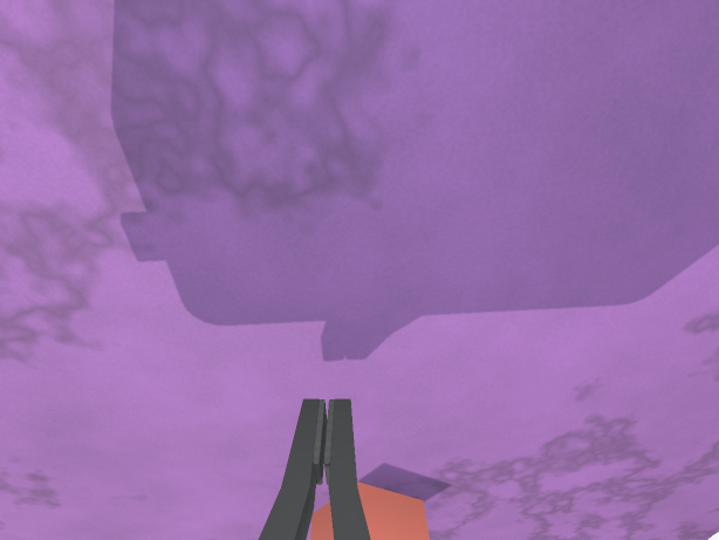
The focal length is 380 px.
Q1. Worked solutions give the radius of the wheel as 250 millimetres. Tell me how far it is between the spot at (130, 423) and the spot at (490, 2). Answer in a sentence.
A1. It comes to 156 millimetres.

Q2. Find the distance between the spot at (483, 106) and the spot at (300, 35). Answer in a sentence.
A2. I'd say 36 millimetres.

